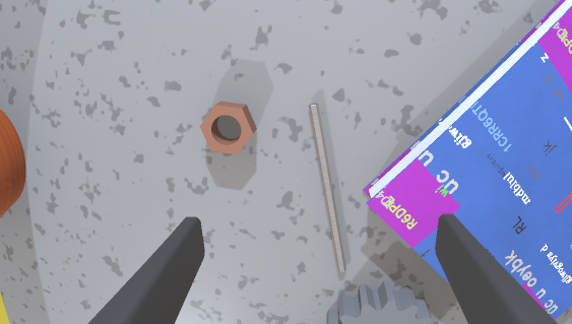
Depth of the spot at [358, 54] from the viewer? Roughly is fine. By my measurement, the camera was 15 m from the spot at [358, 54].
About 15 cm, going by the photo. Is 15 m a typo?
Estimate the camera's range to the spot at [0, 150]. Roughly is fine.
The spot at [0, 150] sits about 16 cm away.
